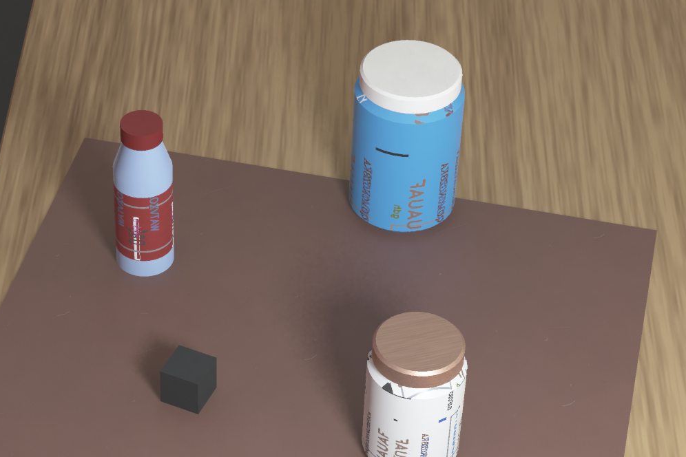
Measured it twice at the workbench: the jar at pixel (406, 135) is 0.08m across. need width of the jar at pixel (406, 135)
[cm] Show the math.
Actual span = 8.0 cm, as given
There's nothing to calculate: the width is 8.0 cm.
